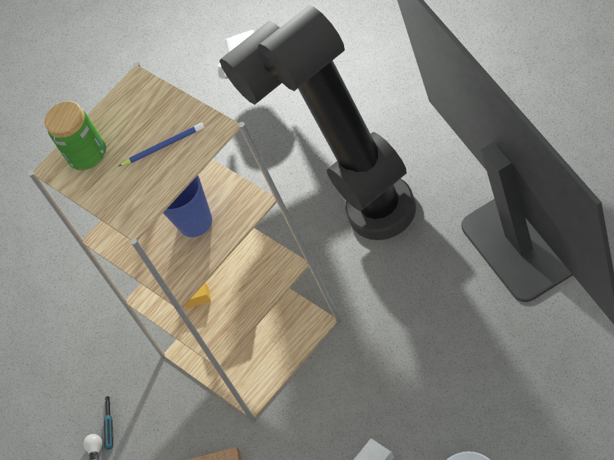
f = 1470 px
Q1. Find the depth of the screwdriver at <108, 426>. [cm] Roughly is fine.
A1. Estimated at 266 cm.

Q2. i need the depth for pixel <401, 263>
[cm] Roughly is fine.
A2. Its depth is about 270 cm.

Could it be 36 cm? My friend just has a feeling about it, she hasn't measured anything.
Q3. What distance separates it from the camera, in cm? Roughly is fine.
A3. About 270 cm.

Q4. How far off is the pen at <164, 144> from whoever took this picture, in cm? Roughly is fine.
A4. It's 219 cm away.

